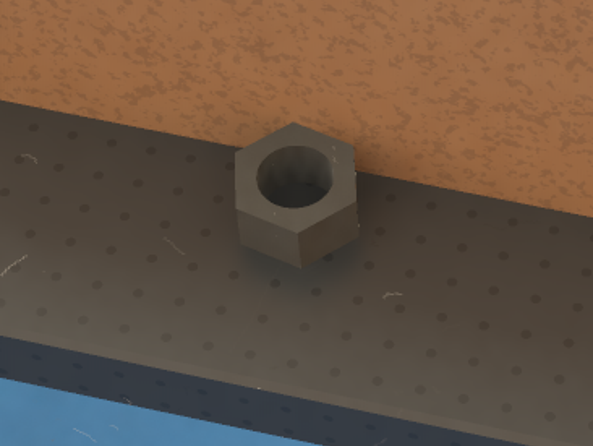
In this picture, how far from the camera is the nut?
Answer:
622 millimeters
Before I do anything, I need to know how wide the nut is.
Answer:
32 millimeters
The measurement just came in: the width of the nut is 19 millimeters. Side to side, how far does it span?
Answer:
19 millimeters
